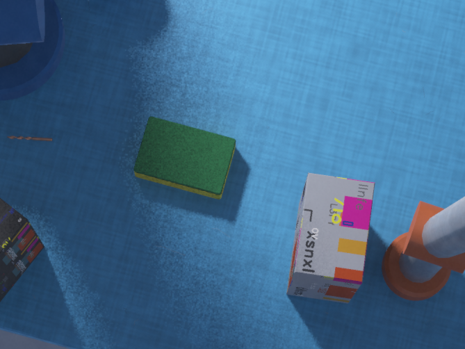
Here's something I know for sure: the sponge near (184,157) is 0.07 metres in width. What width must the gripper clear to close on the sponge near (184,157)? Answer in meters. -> 0.07 metres.
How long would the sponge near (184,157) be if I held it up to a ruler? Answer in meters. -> 0.1 metres.
